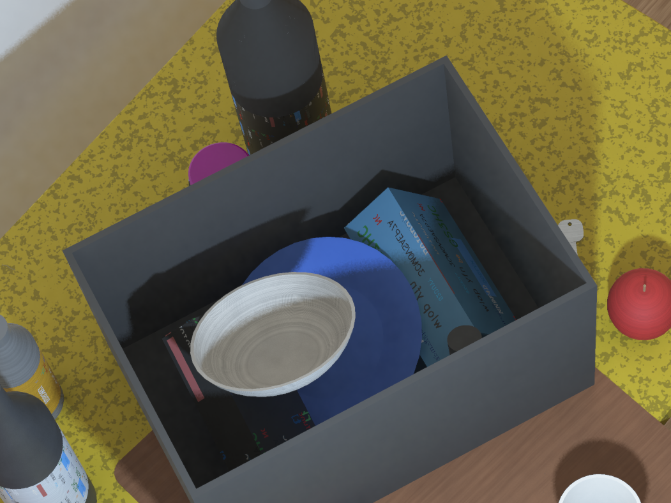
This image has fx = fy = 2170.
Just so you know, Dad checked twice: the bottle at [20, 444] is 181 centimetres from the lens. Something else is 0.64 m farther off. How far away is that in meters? 2.45 m
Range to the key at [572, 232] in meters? 2.08 m
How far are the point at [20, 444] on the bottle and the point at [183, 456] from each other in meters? 0.24 m
